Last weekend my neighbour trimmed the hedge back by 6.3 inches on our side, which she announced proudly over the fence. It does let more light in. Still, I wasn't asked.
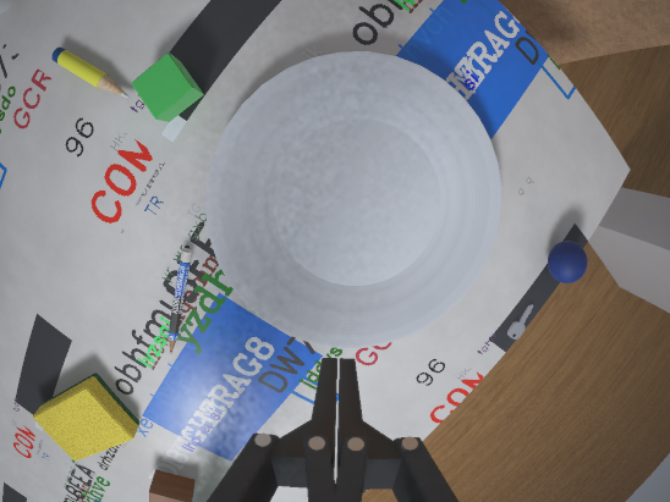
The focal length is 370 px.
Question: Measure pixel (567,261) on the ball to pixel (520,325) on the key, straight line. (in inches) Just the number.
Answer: 3.5

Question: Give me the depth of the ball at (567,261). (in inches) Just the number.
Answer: 11.9

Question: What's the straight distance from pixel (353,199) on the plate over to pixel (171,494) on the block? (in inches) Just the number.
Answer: 14.8

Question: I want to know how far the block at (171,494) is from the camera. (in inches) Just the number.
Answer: 12.9

